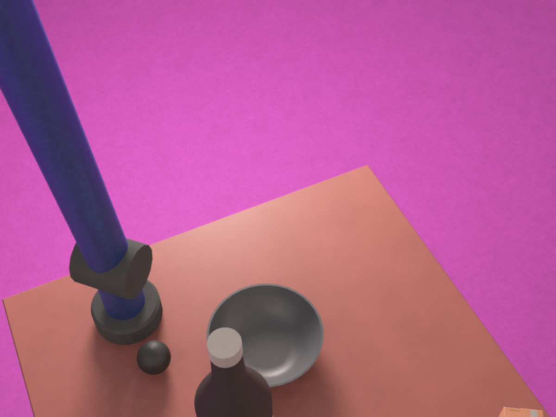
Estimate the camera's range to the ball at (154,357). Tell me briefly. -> The z-distance from the camera to the ball at (154,357) is 93.4cm.
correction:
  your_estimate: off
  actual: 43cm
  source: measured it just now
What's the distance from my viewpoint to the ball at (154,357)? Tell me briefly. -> Seen from the camera, the ball at (154,357) lies at a depth of 43cm.
